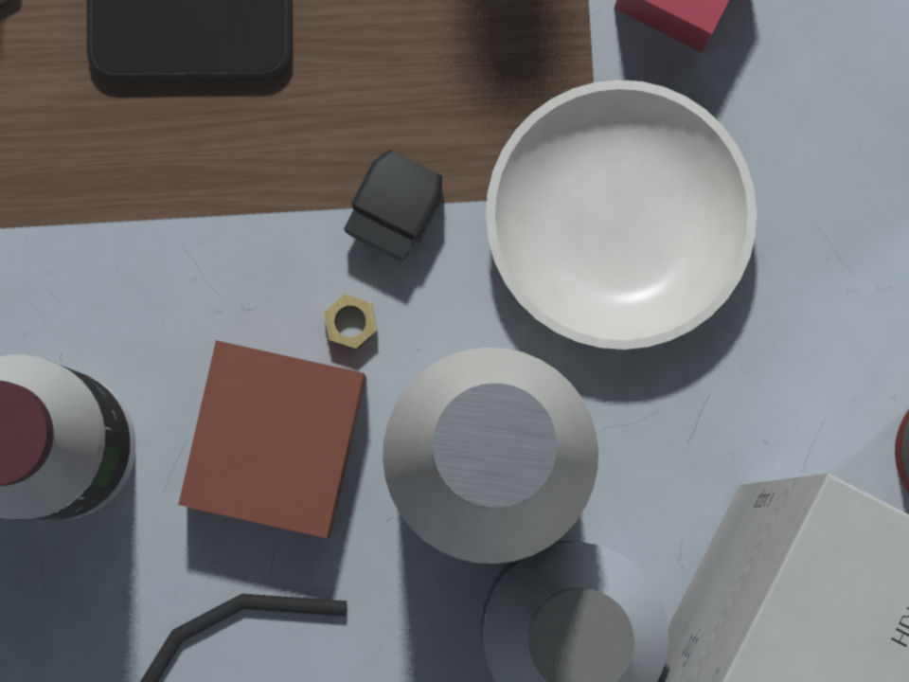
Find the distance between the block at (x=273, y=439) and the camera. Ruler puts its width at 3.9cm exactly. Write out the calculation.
Real span = 3.9 cm (as stated)
Edge pixels: (197, 422), (349, 456)
Apparent span = √((349 - 197)² + (456 - 422)²) = 156 px
Focal length ≈ 2510 px
Depth = focal length · real span / apparent span = 2510 · 3.9 / 156 = 62.8 cm
